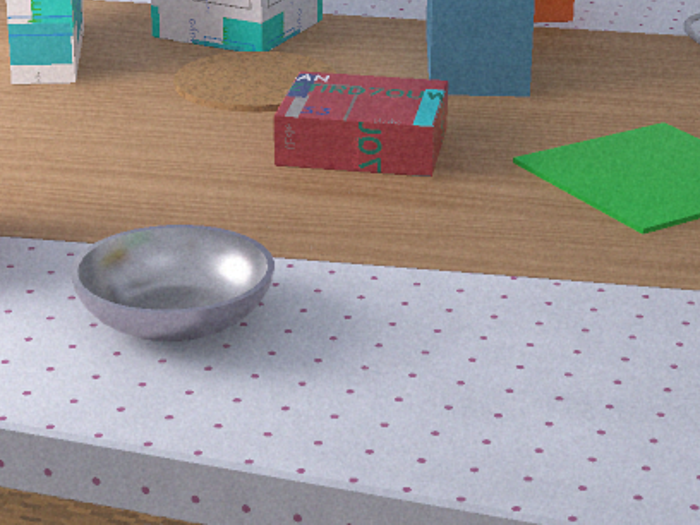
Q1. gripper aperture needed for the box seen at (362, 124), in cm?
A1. The box seen at (362, 124): about 8.7 cm.

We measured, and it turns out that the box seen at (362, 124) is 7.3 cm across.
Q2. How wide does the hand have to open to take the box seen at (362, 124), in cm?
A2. 7.3 cm, as you mentioned.

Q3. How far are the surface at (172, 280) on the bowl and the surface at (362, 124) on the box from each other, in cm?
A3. I get 13.6 cm.

